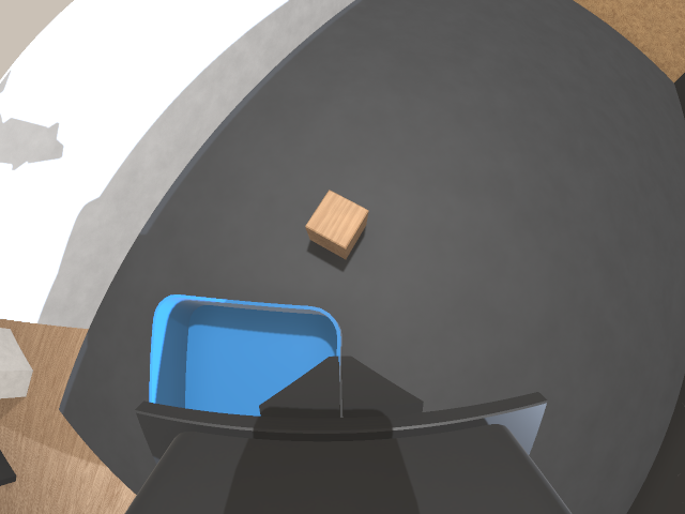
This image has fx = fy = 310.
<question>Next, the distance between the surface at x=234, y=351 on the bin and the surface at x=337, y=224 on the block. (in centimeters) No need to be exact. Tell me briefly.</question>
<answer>It's about 19 cm.</answer>
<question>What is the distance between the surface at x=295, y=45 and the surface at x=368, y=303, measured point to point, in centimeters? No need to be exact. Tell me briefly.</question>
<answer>About 89 cm, straight-line.</answer>
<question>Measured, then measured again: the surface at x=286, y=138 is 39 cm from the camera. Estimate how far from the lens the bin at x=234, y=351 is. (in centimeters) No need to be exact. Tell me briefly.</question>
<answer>The depth is 32 cm.</answer>
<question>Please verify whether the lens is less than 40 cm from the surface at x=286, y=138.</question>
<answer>Yes</answer>
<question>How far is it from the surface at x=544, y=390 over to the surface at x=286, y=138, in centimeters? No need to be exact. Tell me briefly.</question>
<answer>I get 47 cm.</answer>
